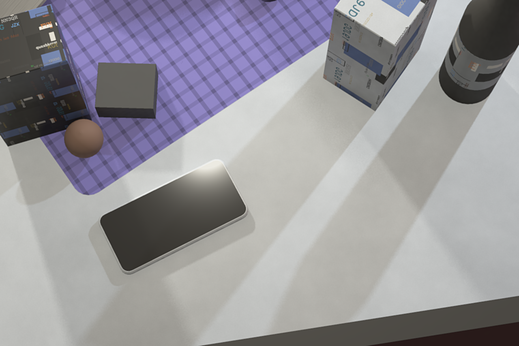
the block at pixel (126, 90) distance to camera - 109 cm.
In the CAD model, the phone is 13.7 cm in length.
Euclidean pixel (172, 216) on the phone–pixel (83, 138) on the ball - 11.5 cm.
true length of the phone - 13.7 cm.
